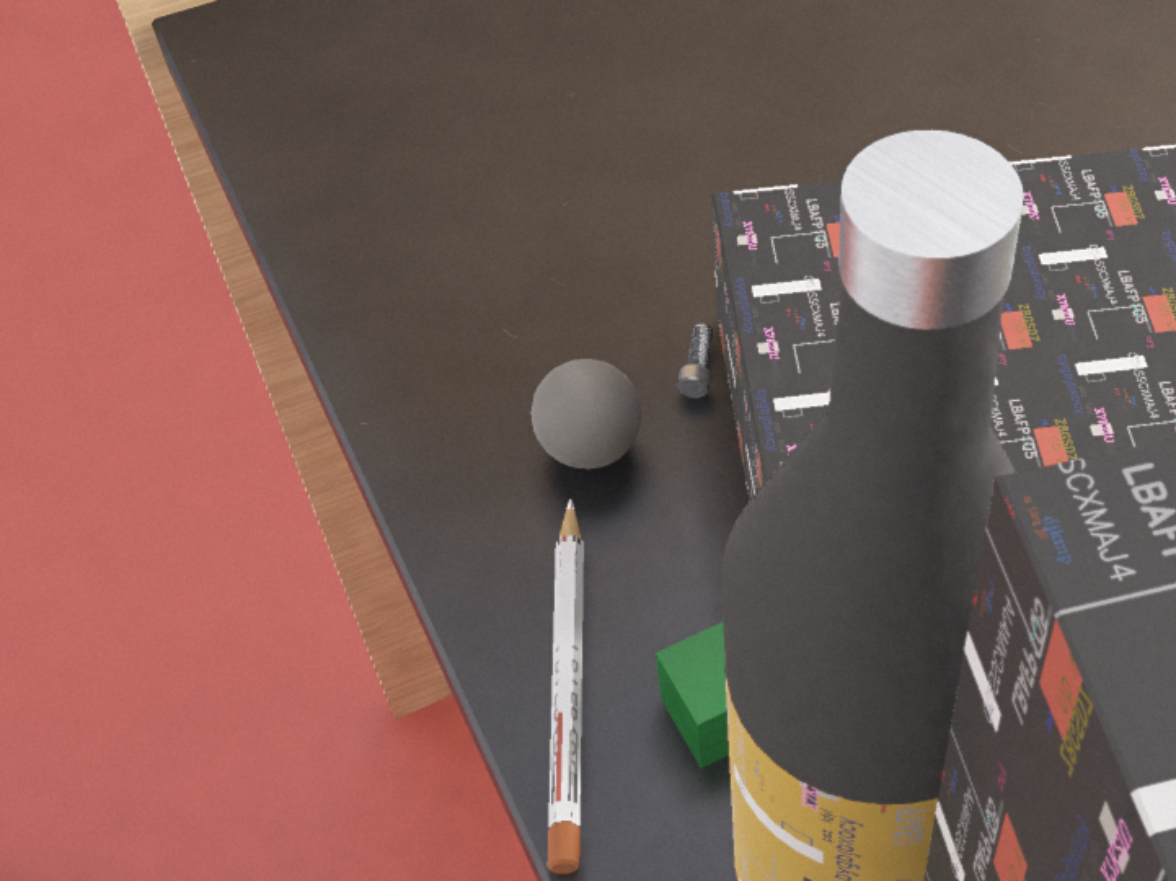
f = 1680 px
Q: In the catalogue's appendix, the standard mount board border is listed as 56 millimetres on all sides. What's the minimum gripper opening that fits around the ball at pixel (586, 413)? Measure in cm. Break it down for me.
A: Distance ≈ 59.8 cm
Endpoints: (532, 413), (640, 413)
Size in pixels = 640 - 532 = 108 px
Physical size = distance · size in pixels / focal length = 59.8 · 108 / 1680 = 3.8 cm
